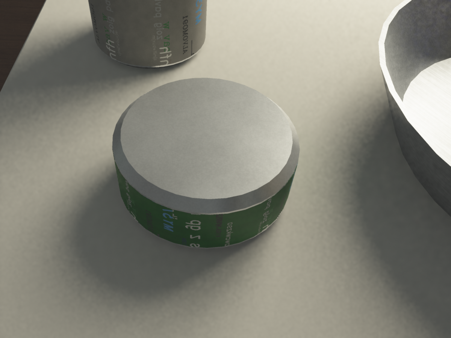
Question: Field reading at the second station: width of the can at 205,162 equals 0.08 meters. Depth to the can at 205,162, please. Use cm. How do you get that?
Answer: True size ≈ 8.0 cm (as stated)
Edge pixels: (116, 170), (298, 155)
Apparent size = √((298 - 116)² + (170 - 155)²) = 183 px
Focal length ≈ 440 px
Depth = focal length · true size / apparent size = 440 · 8.0 / 183 = 19.2 cm
